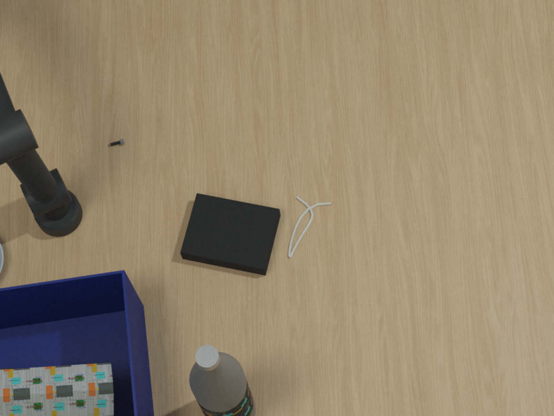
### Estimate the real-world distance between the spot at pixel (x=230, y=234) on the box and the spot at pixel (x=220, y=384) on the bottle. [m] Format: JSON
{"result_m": 0.35}

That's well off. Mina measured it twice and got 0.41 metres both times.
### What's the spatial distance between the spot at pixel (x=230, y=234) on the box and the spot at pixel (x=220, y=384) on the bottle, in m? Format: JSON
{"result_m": 0.41}

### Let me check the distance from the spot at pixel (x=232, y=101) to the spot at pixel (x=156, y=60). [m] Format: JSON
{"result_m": 0.18}

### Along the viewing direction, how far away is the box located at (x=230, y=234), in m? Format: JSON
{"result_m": 2.27}

